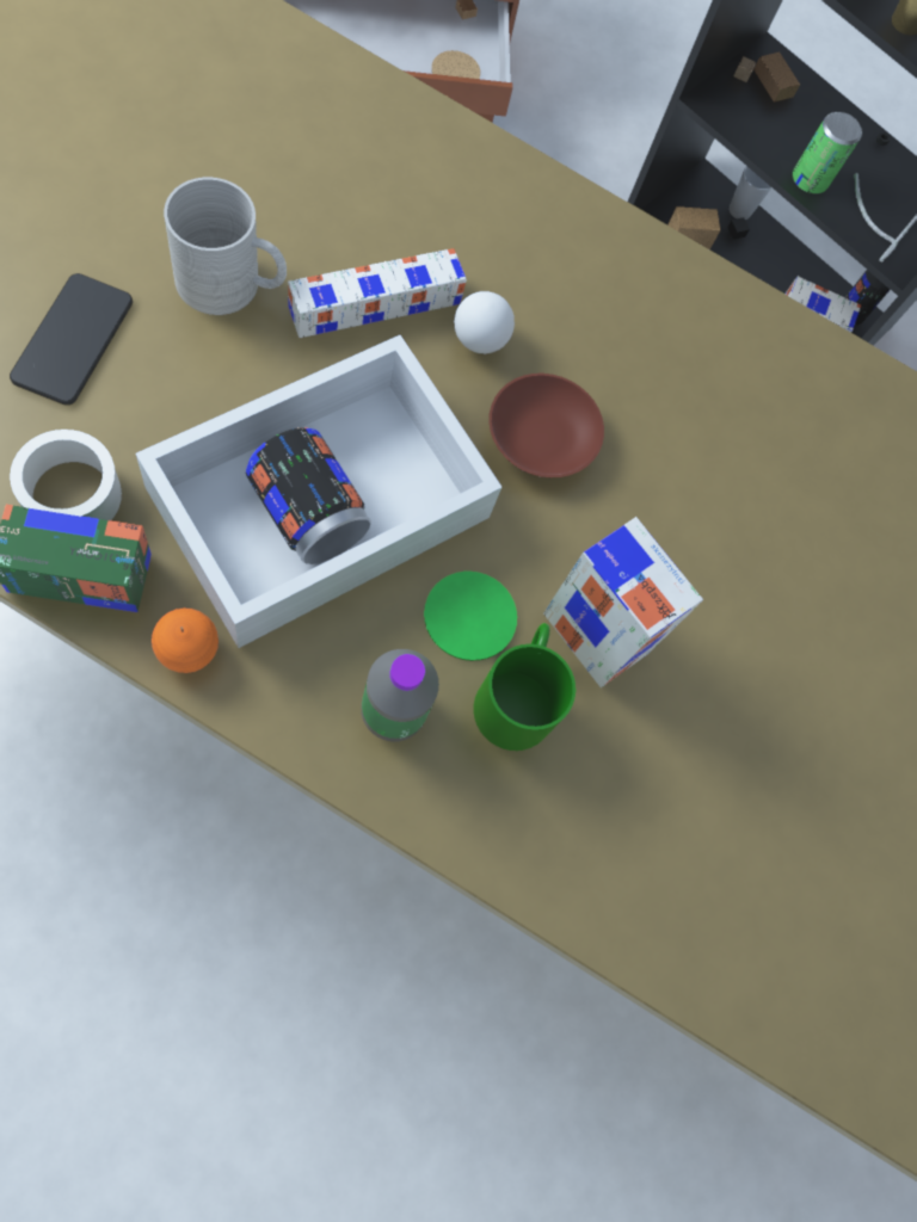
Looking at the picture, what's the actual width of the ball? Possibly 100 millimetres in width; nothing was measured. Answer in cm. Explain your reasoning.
Distance: about 119.3 cm
Edge pixels: (463, 343), (505, 301)
Size in the image = sqrt((505 - 463)^2 + (343 - 301)^2) = 59 px
Focal length: about 1090 px
Physical size = distance * size in the image / focal length = 119.3 * 59 / 1090 = 6.5 cm
